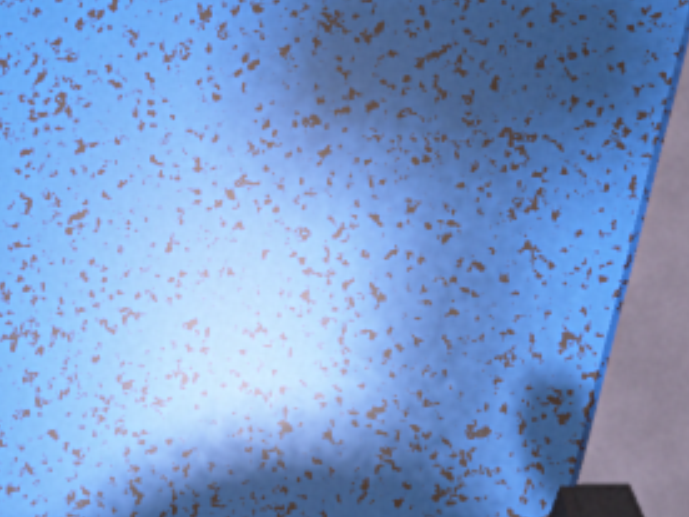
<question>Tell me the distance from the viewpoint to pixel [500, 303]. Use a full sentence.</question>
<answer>The camera sees pixel [500, 303] at a depth of 19.7 cm.</answer>
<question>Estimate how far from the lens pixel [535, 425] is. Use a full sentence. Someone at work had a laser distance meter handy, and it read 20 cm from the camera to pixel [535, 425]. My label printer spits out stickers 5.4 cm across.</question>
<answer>The camera is separated from pixel [535, 425] by 20 cm.</answer>
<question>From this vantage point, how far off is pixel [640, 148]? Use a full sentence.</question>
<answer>Relative to the camera, pixel [640, 148] sits at a depth of 20.2 cm.</answer>
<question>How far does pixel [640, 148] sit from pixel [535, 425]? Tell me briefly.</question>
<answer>Straight-line distance, pixel [535, 425] to pixel [640, 148]: 5.7 cm.</answer>
